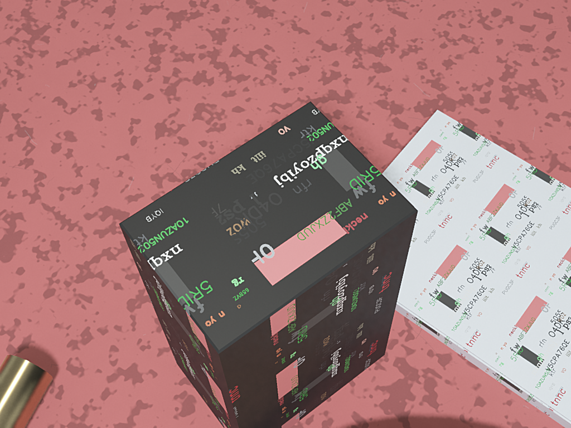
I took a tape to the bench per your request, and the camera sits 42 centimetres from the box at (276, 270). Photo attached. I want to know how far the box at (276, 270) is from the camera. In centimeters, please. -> I'll go with the given 42 cm.
